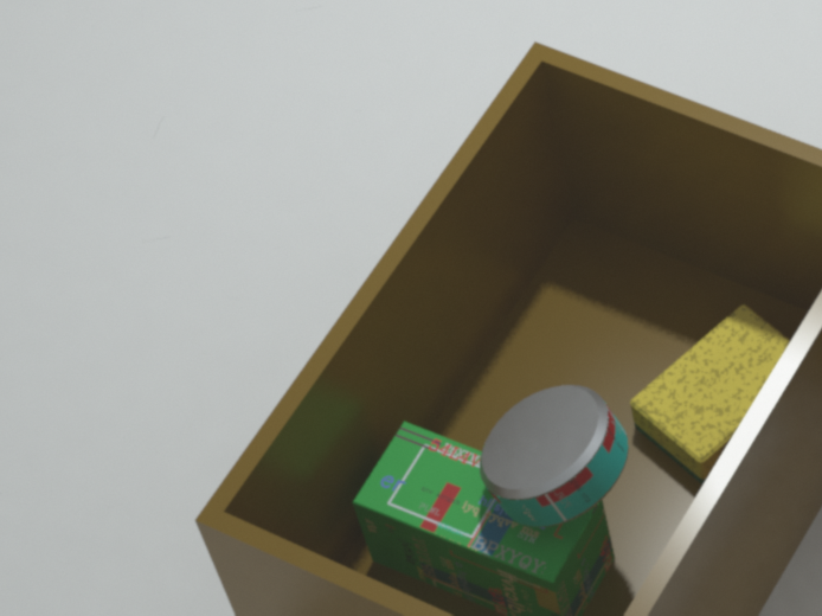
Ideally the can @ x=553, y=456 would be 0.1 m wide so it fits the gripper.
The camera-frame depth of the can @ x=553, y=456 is 1.81 m.
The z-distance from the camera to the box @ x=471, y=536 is 1.85 m.
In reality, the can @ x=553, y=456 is 0.08 m wide.
